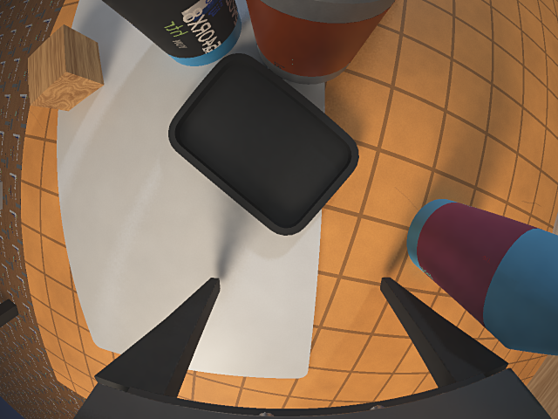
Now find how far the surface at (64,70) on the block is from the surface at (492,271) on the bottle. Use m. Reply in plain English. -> Roughly 0.239 meters.
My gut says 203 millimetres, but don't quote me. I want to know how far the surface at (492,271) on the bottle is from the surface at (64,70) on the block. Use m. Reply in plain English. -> Estimated: 0.239 meters.
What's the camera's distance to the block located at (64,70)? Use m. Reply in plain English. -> 0.098 meters or so.
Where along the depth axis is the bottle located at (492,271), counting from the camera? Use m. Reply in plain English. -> It's roughly 0.076 meters from the lens.
